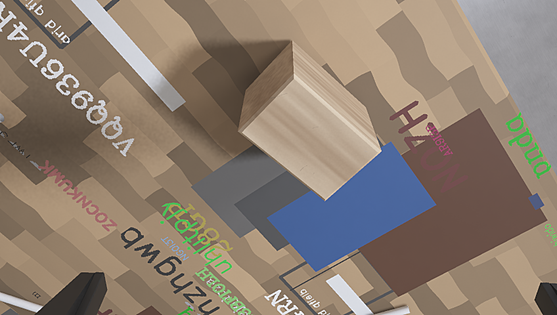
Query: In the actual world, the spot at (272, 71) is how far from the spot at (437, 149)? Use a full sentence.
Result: Measured in 3D, the distance from the spot at (272, 71) to the spot at (437, 149) is 87 millimeters.
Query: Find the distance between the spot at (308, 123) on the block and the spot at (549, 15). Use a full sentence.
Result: The 3D distance between the spot at (308, 123) on the block and the spot at (549, 15) comes to 1059 millimeters.
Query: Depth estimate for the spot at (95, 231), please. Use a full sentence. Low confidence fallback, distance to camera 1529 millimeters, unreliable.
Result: The camera is separated from the spot at (95, 231) by 258 millimeters.
